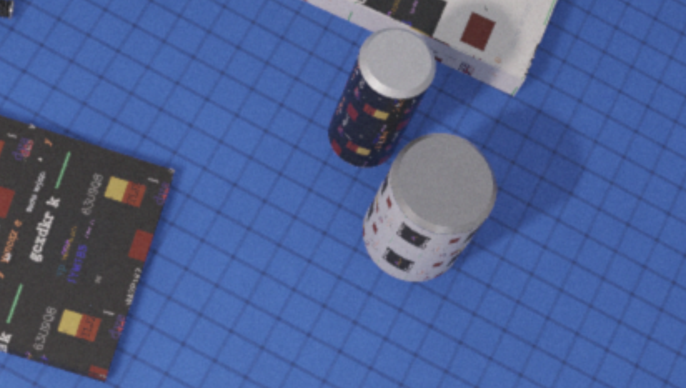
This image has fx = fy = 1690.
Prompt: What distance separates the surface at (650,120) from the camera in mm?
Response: ~1317 mm

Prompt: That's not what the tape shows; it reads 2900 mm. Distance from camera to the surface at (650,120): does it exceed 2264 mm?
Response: Yes

